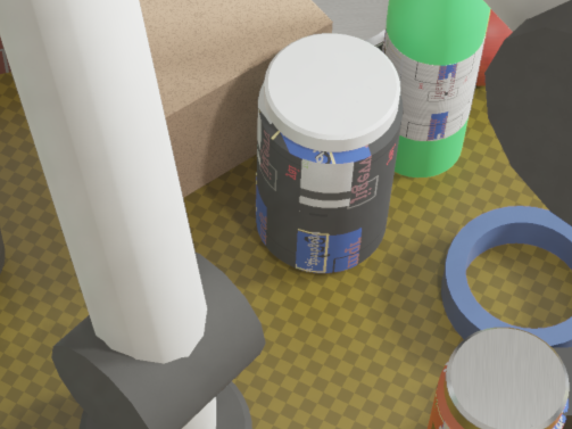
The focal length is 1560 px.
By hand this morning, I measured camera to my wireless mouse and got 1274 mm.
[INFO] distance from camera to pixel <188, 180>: 986 mm
